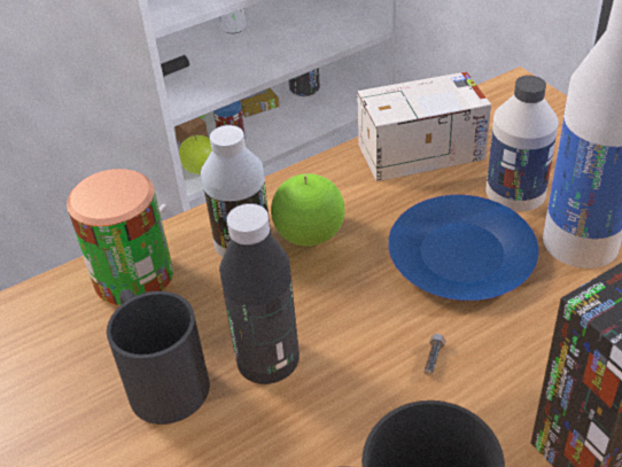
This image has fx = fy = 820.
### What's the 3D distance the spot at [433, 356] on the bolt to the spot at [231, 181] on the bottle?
Approx. 0.238 meters.

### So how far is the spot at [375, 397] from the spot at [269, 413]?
Approx. 0.089 meters.

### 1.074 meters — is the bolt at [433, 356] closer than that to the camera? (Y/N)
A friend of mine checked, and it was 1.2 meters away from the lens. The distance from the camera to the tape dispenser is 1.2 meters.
N.

